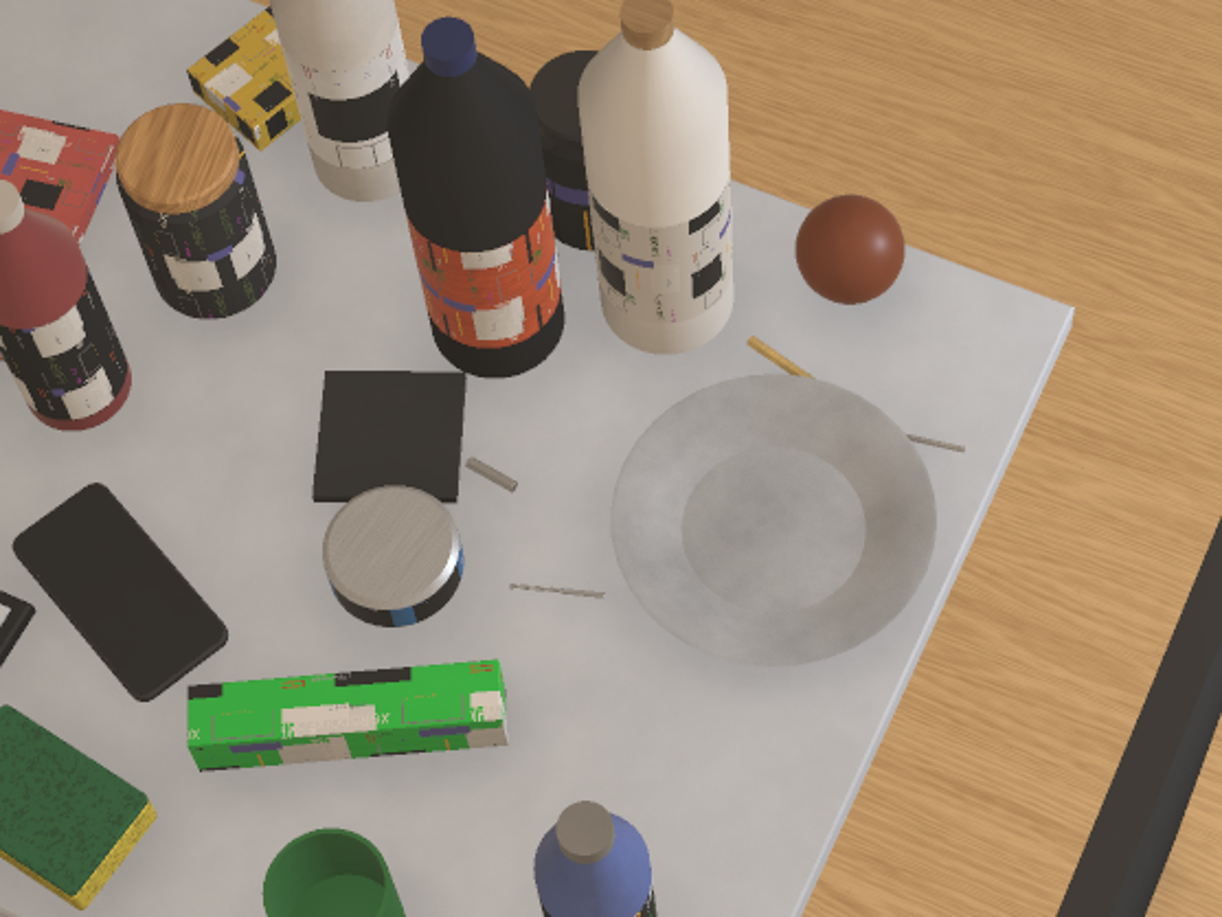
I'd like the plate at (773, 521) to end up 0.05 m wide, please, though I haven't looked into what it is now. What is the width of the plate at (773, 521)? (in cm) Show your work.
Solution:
Depth ≈ 170.3 cm
Edges: (611, 519), (935, 519)
Apparent size = 935 - 611 = 324 px
Focal length ≈ 2740 px
Actual size = depth · apparent size / focal length = 170.3 · 324 / 2740 = 20.1 cm
